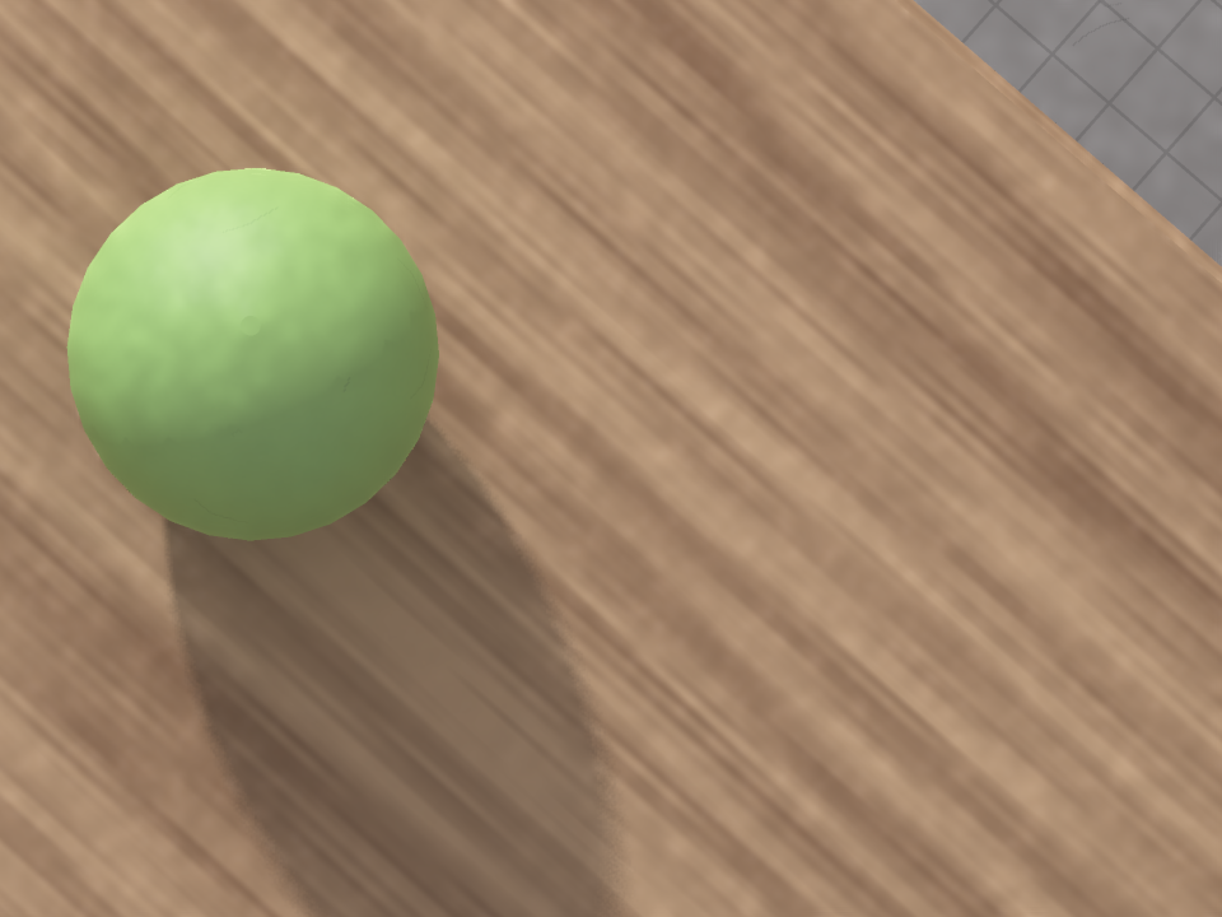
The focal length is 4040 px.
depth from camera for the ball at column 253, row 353 approximately 41cm
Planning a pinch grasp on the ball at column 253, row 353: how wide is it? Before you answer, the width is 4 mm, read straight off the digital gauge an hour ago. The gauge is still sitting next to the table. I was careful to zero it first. That 4 mm doesn't fit this picture. I'd estimate 4cm.
